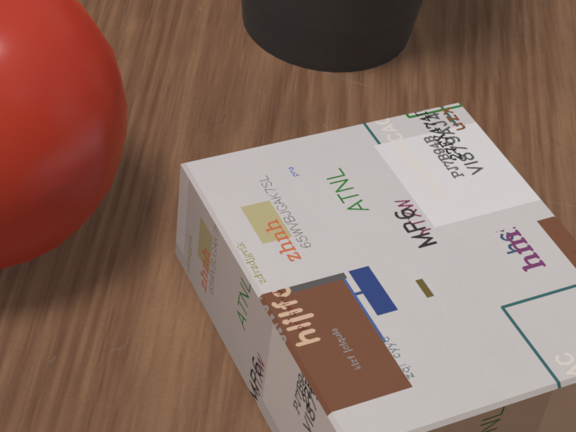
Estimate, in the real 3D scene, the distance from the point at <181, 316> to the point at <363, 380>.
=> 2.3 inches
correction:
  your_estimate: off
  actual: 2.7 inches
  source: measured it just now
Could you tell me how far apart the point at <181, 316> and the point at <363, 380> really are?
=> 2.7 inches
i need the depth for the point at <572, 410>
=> 11.4 inches
